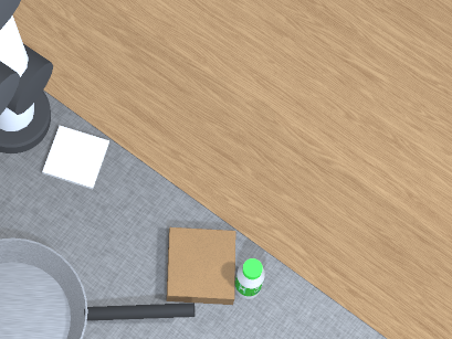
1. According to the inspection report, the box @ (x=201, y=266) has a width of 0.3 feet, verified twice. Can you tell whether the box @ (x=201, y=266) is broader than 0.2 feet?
yes
